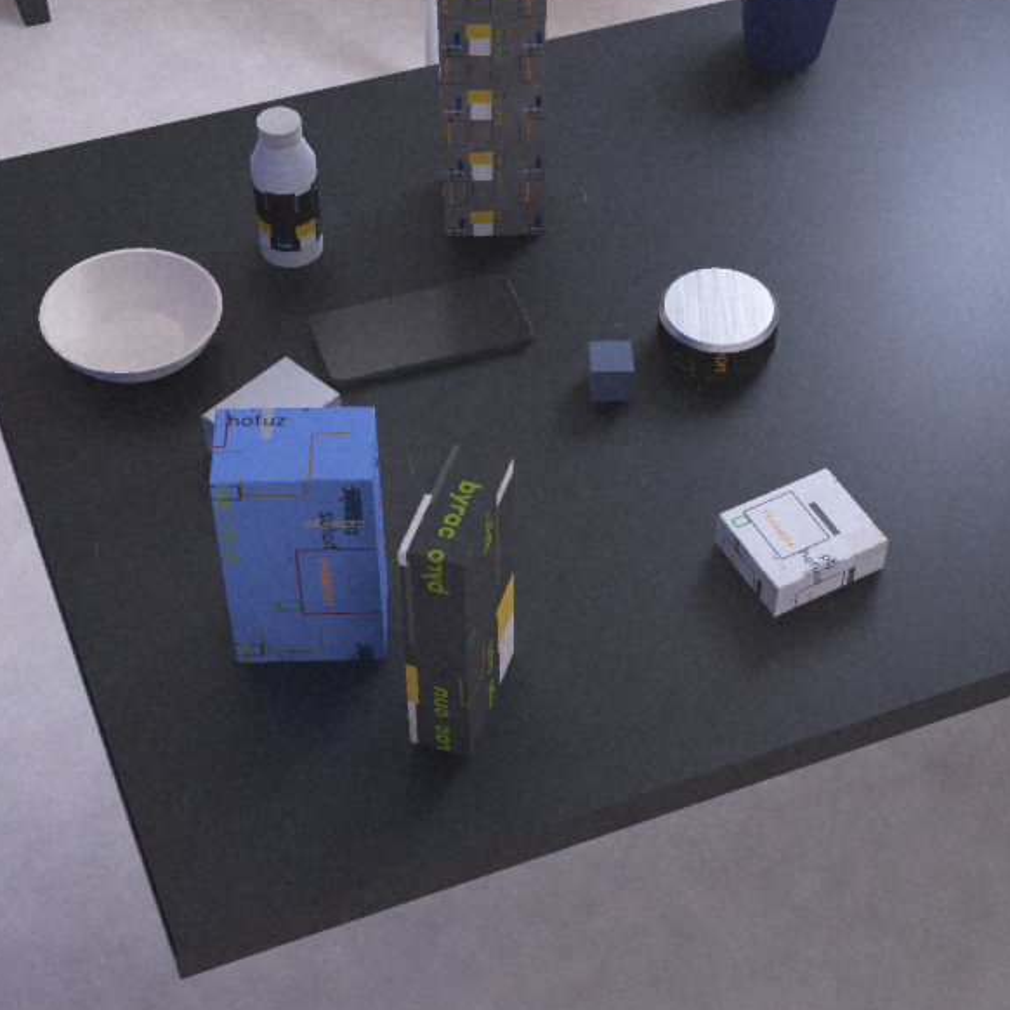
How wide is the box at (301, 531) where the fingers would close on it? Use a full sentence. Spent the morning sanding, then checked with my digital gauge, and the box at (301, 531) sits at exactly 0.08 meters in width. The true width of the box at (301, 531) is 0.08 meters.
